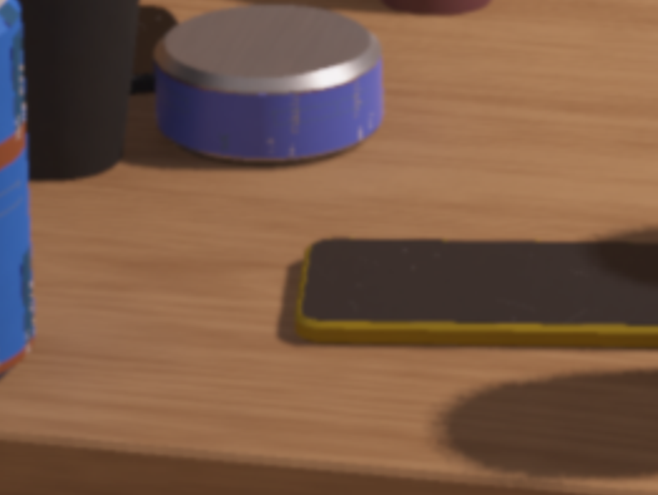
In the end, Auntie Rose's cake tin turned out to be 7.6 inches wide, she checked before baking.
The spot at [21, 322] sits 49 inches from the camera.
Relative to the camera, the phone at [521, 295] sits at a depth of 50 inches.
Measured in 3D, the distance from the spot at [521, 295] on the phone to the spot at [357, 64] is 6 inches.
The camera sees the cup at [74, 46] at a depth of 54 inches.
